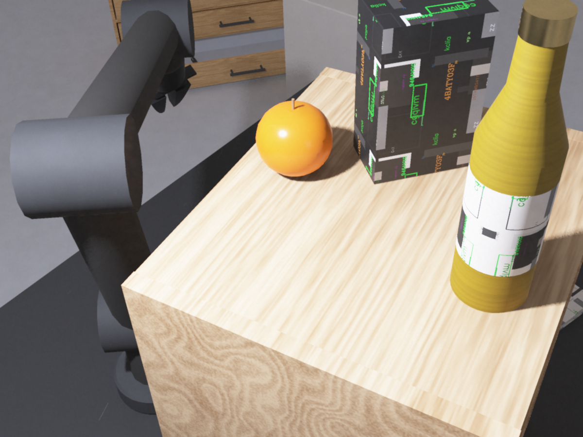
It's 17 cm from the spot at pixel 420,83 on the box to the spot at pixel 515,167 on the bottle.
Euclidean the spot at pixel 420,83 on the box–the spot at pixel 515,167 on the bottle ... 17 cm
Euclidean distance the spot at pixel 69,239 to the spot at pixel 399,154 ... 176.7 cm
